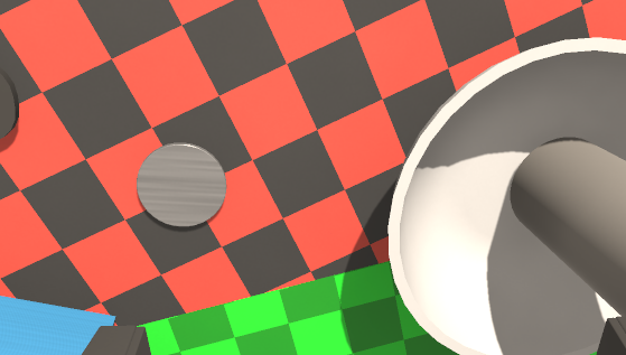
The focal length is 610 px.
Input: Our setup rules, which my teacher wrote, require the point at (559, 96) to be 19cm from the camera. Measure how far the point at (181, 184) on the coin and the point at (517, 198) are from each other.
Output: Approx. 9.7cm.
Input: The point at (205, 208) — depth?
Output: Approx. 17.7cm.
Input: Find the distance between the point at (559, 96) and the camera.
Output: Approx. 17.3cm.
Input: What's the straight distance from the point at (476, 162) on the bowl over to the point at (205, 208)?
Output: Approx. 8.1cm.
